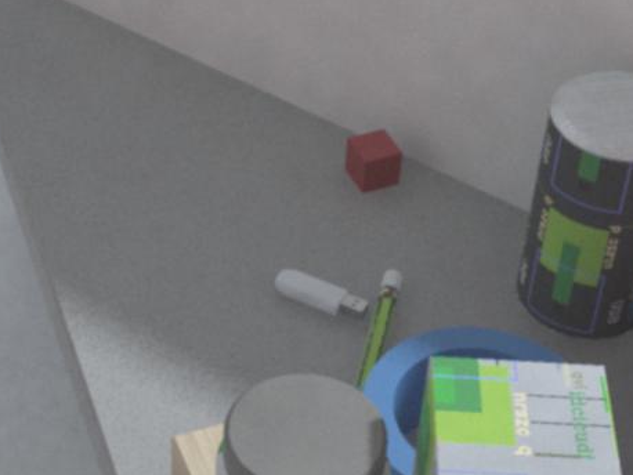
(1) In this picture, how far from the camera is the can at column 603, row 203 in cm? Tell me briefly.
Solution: Depth: 76cm.
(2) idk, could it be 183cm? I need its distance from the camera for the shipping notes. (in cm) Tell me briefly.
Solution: Approximately 76cm.
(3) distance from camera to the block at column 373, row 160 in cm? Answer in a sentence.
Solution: It's roughly 88cm from the lens.
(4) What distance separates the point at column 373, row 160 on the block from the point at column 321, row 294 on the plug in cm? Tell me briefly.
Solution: approx 10cm
